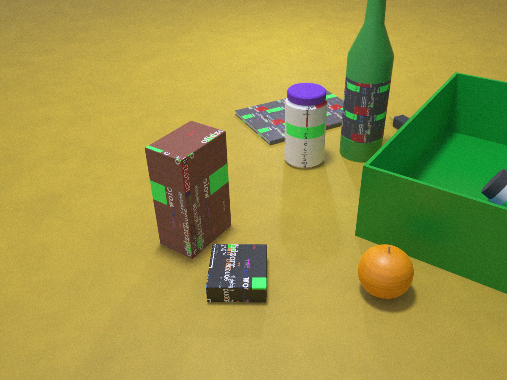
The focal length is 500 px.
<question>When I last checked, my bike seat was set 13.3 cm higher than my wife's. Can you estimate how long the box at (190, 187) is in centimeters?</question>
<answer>roughly 17.7 cm</answer>
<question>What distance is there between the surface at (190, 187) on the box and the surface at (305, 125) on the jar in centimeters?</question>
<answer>roughly 27.8 cm</answer>
